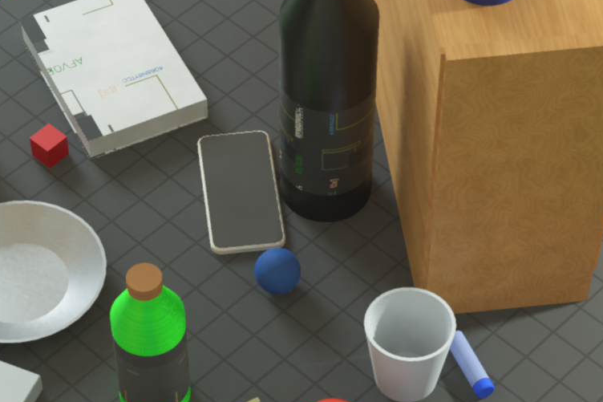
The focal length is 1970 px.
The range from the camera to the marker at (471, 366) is 175 cm.
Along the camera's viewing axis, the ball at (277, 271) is 179 cm out.
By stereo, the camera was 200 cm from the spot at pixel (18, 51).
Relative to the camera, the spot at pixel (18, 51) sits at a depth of 200 cm.
